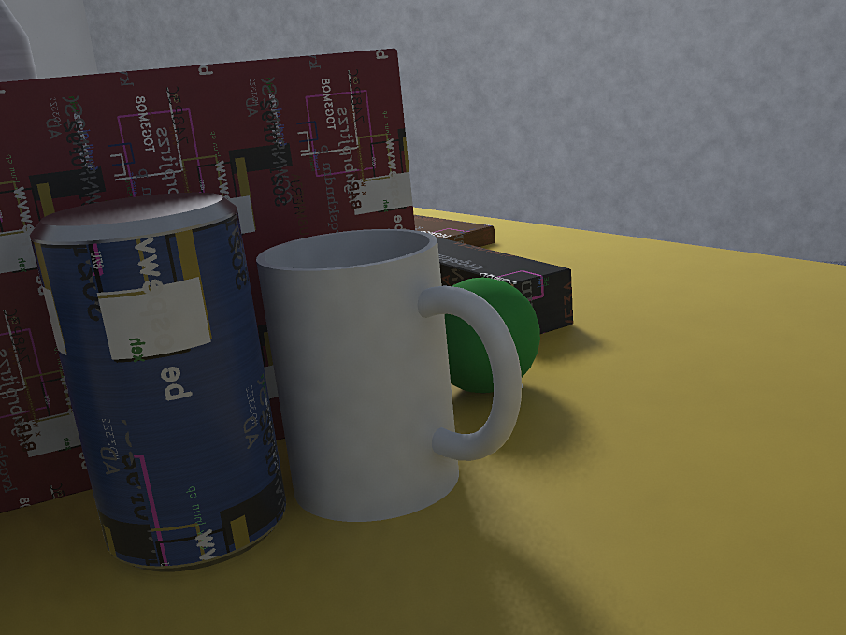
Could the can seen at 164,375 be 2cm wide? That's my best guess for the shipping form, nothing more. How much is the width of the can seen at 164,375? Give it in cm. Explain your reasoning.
Distance from the camera ~ 30.2 cm
Edges: (70, 398), (262, 366)
Size in pixels = sqrt((262 - 70)**2 + (398 - 366)**2) = 195 px
Focal length ~ 890 px
Physical size = distance from the camera * size in pixels / focal length = 30.2 * 195 / 890 = 6.6 cm
